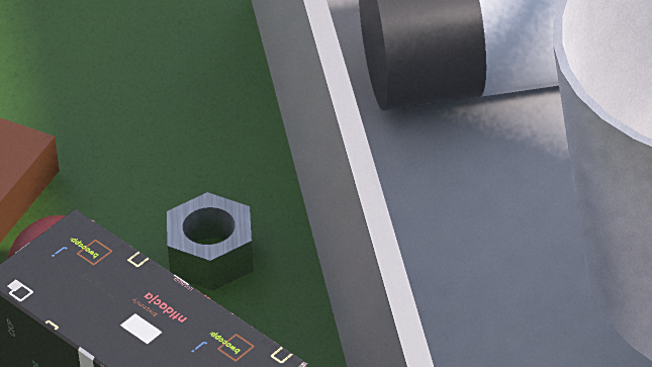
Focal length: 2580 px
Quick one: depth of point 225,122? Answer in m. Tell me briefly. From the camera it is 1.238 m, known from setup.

1.238 m, as you mentioned.

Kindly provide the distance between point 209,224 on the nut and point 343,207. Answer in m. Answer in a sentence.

I get 0.136 m.

